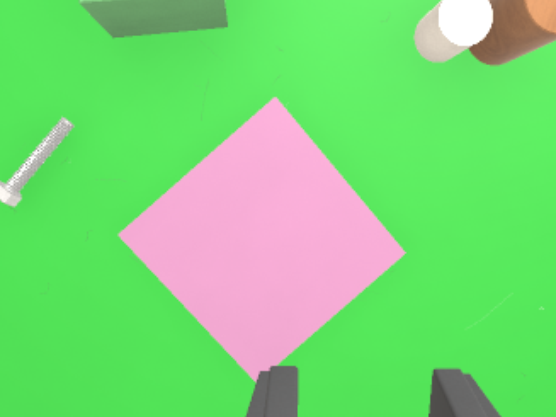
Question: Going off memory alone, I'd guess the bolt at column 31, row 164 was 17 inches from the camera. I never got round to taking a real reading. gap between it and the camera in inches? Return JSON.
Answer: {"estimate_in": 9.1}

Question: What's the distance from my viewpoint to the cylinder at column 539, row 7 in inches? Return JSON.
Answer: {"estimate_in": 7.5}

